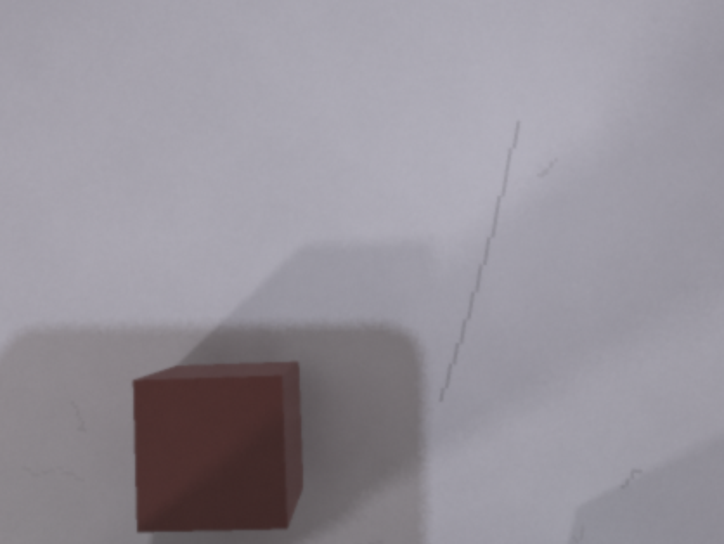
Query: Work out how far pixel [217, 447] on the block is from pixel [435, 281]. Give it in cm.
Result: 4.1 cm
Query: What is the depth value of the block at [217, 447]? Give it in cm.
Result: 8.7 cm
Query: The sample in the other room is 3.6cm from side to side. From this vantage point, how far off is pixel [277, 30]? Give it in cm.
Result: 10.8 cm
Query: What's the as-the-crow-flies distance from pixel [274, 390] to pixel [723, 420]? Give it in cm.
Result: 6.8 cm
